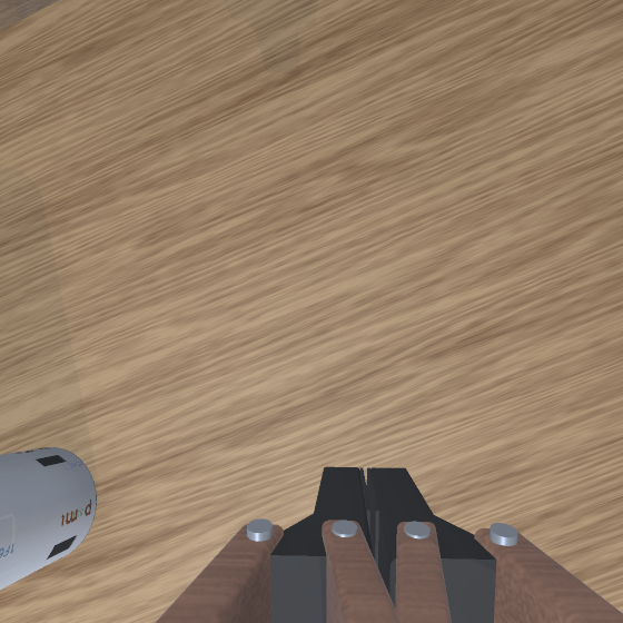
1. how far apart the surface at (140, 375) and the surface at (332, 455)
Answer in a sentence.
I'd say 0.129 metres.
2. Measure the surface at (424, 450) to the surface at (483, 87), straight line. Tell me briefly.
Straight line: 0.223 metres.
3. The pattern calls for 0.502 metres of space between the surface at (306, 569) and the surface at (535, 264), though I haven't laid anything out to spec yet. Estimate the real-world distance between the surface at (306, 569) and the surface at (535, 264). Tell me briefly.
0.238 metres
